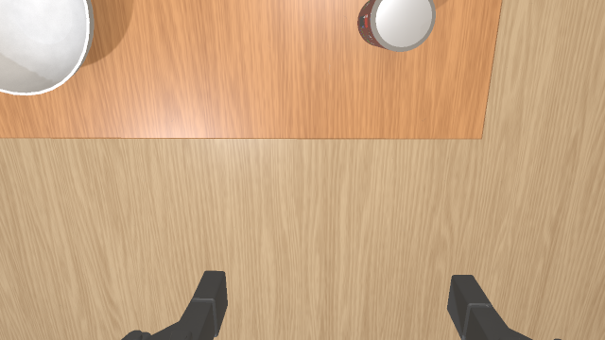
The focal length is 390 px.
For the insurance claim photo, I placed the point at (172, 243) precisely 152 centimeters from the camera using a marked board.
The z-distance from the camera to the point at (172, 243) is 152 centimeters.
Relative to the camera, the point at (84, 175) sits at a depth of 144 centimeters.
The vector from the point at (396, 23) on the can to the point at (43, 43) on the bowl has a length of 41 centimeters.
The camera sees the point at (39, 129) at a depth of 51 centimeters.
